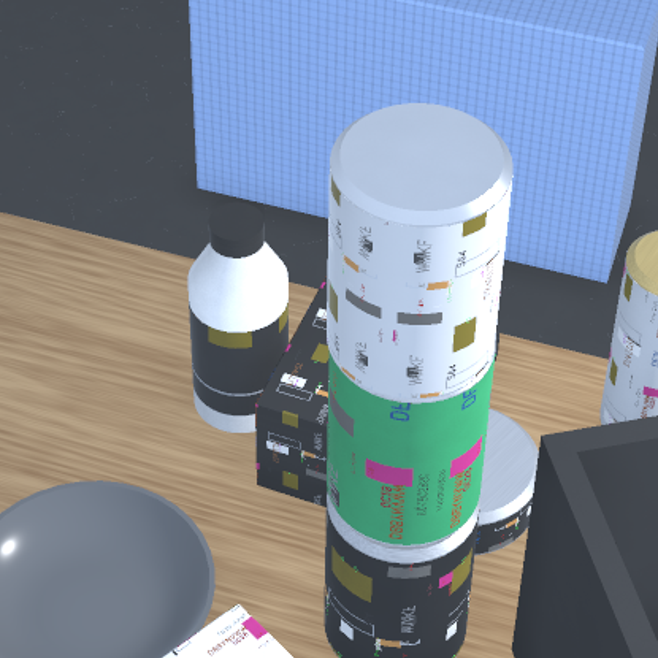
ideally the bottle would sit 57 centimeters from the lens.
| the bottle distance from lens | 100 centimeters |
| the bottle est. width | 5 centimeters |
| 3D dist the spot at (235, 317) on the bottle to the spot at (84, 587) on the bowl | 16 centimeters |
